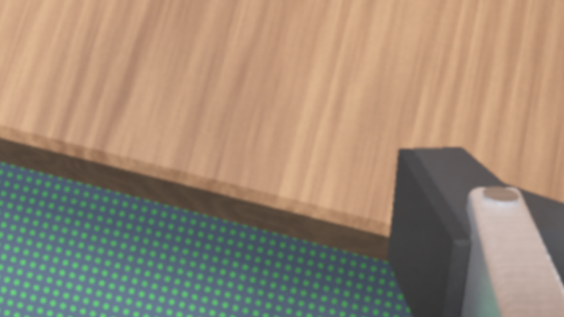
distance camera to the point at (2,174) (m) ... 0.959
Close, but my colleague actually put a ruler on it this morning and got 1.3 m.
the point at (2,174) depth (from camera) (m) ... 1.3
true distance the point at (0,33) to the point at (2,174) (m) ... 1.13
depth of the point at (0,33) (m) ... 0.229
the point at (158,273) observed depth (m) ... 1.281
